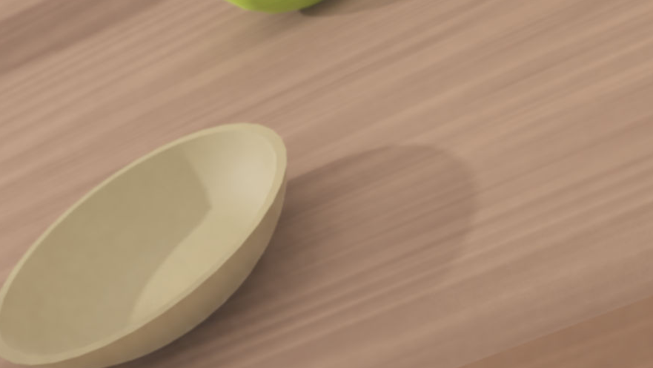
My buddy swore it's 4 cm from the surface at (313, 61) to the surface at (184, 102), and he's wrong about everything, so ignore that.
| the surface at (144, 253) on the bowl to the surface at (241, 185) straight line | 3.4 cm |
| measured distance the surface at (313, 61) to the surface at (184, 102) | 5.5 cm |
